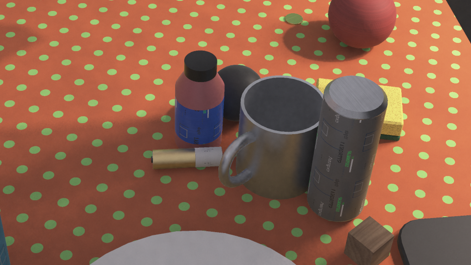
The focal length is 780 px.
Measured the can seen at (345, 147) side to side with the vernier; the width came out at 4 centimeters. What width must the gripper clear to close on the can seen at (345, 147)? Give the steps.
True size ≈ 4.0 cm (given)
Answer: 4.0 cm
